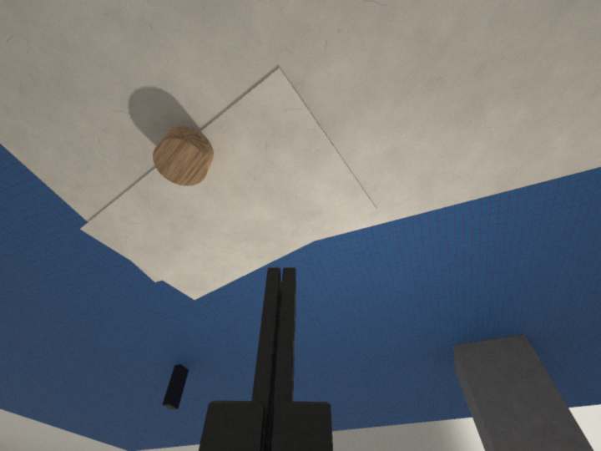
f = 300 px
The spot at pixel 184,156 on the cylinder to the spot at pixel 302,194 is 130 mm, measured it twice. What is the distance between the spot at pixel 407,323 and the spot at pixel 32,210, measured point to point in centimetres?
213.3

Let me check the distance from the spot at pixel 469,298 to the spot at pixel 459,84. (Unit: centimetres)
182.7

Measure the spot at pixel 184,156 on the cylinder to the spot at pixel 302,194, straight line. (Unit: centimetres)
13

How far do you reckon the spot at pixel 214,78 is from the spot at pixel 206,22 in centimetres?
4.1

